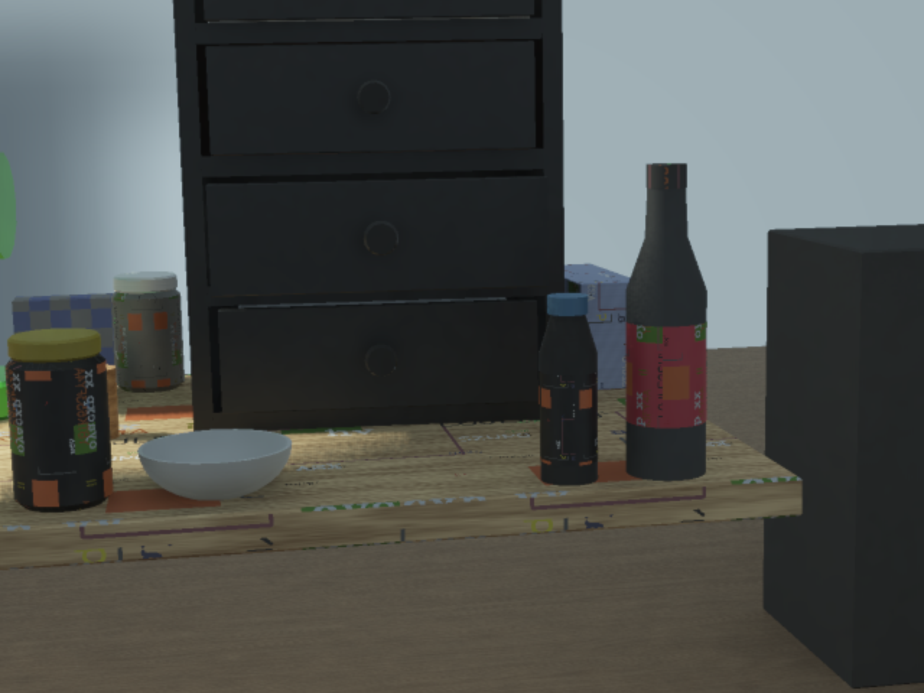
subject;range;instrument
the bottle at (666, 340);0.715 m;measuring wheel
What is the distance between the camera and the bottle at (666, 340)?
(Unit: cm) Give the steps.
Depth ≈ 71.5 cm (from the question)
There's nothing to calculate: the depth is 71.5 cm.
